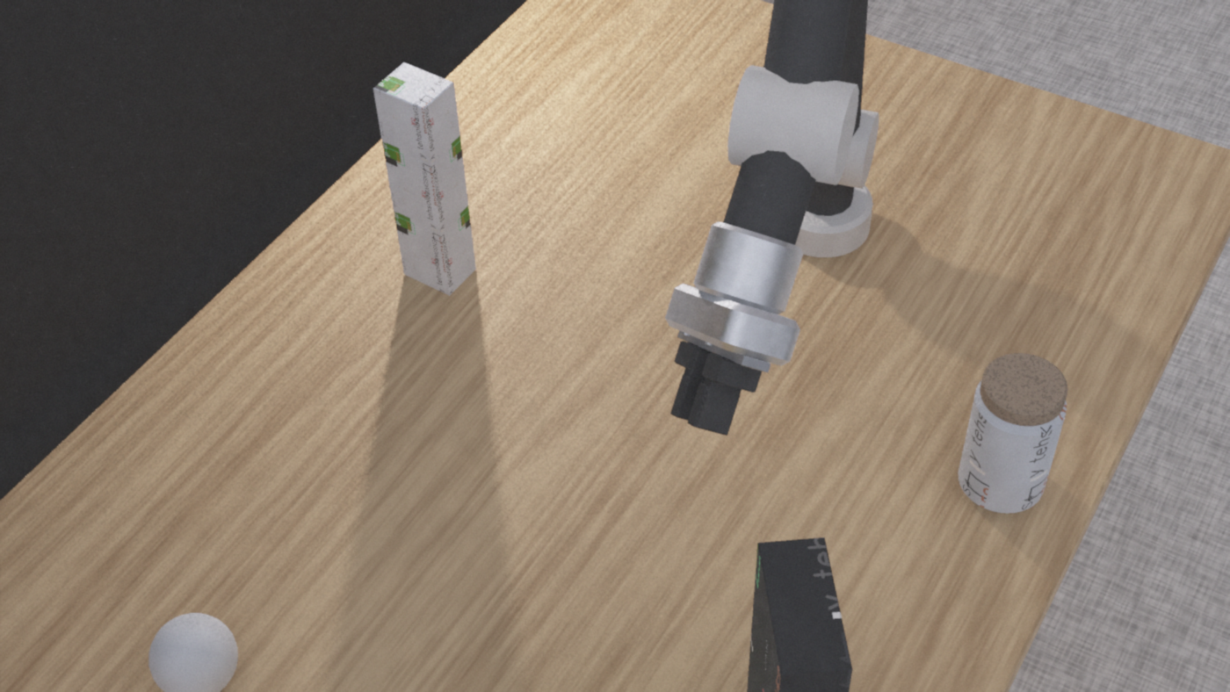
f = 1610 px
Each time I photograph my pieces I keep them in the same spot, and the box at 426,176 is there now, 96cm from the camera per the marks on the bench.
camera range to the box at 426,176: 96cm.
